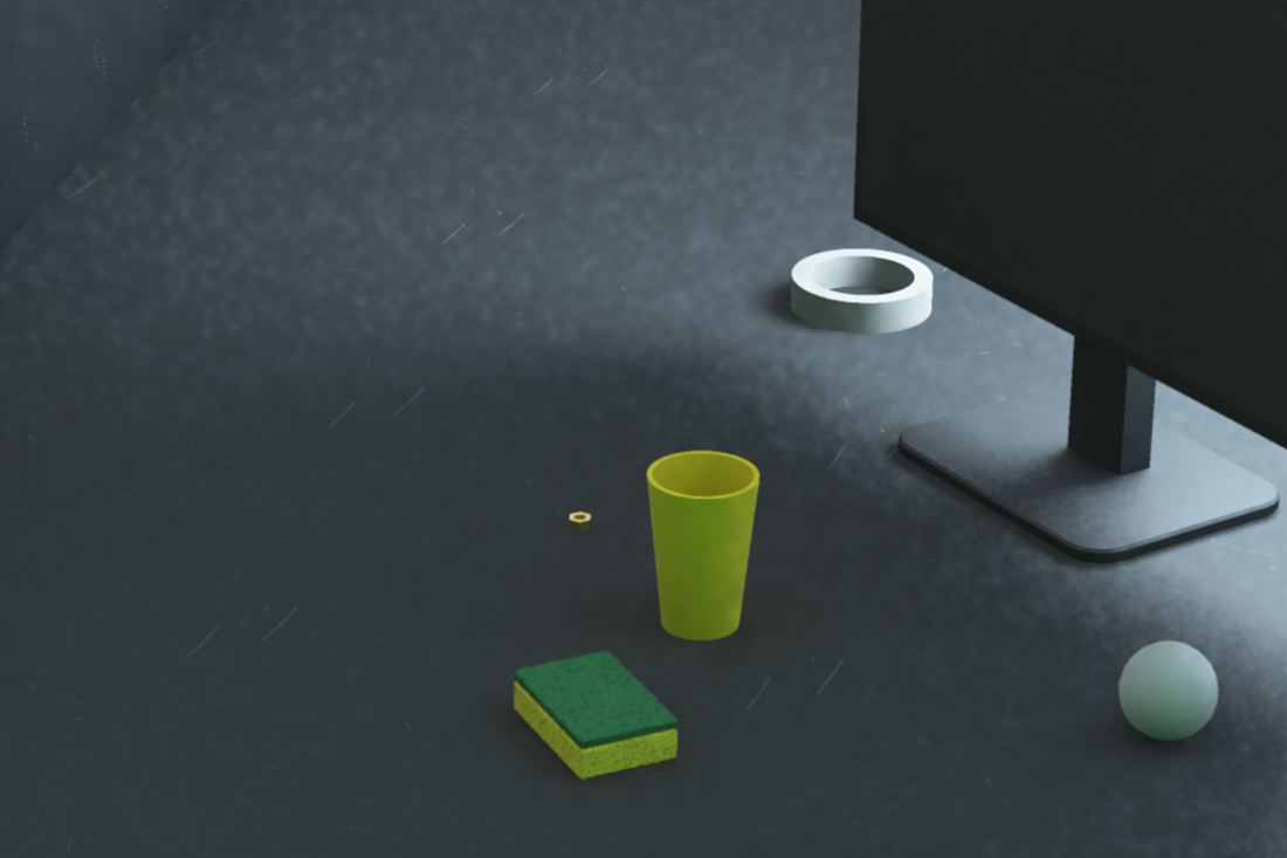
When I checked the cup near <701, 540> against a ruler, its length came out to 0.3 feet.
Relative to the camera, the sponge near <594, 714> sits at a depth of 6 feet.
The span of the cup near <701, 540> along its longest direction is 0.3 feet.
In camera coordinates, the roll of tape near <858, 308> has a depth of 7.5 feet.
